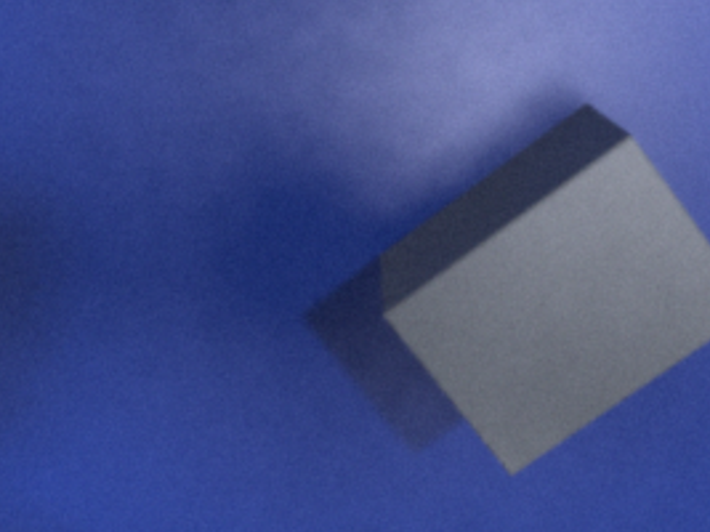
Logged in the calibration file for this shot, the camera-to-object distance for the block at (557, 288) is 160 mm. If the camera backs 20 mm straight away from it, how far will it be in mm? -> 180 mm
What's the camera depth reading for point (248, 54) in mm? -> about 185 mm
